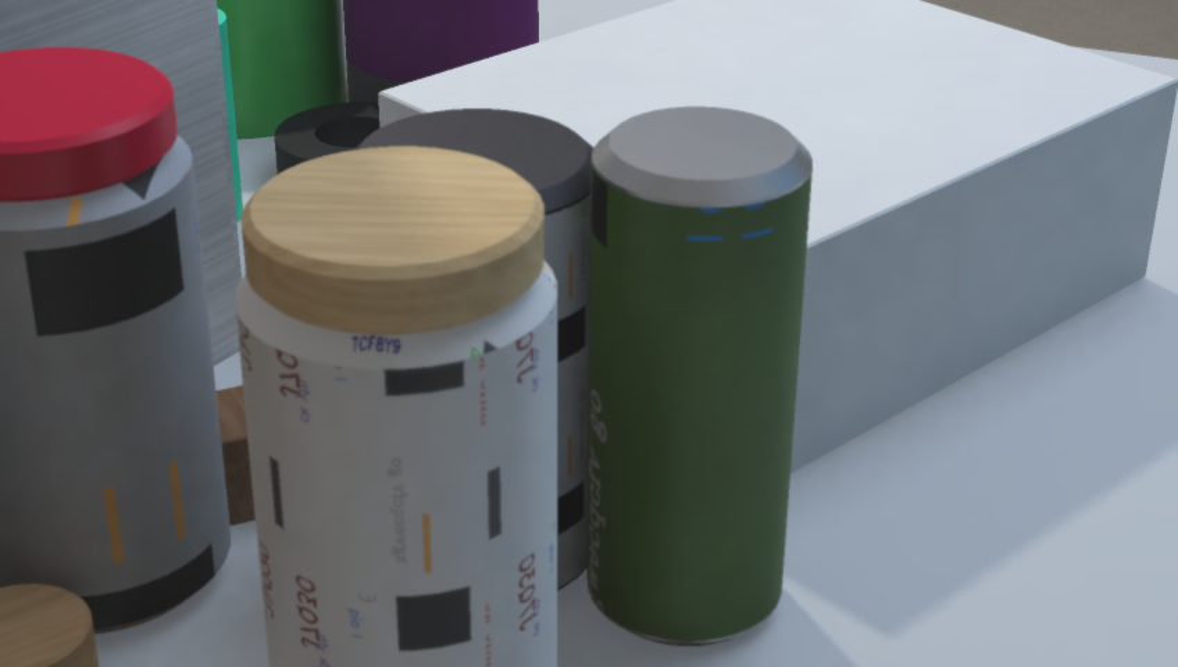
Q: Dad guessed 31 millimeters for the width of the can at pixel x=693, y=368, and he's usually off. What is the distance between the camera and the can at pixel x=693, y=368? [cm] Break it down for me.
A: Physical size ≈ 5.1 cm
Edge pixels: (589, 375), (796, 377)
Size in pixels = √((796 − 589)² + (377 − 375)²) = 207 px
Focal length ≈ 1860 px
Distance from the camera = focal length × physical size / size in pixels = 1860 × 5.1 / 207 = 45.8 cm
